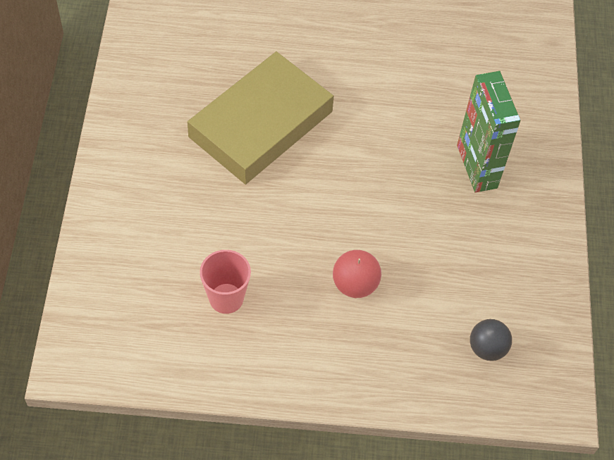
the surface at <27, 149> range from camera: 242 cm
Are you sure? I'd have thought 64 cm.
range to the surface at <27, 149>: 242 cm
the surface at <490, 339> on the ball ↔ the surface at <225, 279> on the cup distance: 37 cm
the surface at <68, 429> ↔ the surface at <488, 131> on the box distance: 104 cm
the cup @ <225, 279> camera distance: 160 cm
